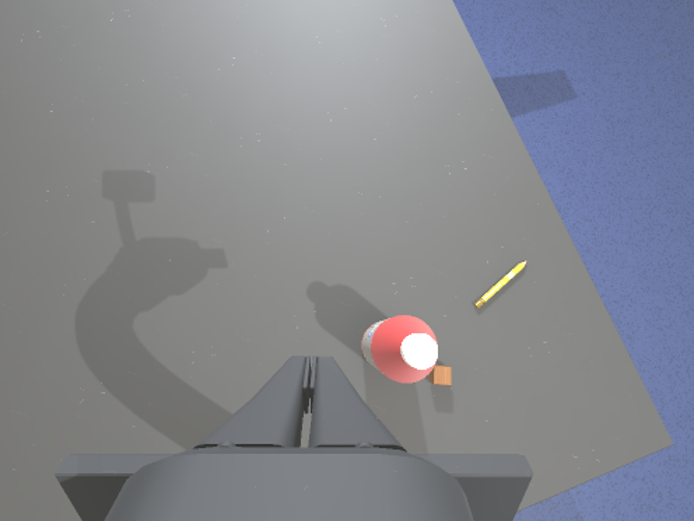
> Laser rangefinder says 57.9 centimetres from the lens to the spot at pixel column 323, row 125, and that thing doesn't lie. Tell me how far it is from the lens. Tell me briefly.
The answer is 57.9 centimetres.
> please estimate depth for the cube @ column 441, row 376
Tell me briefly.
47.5 centimetres from the camera.
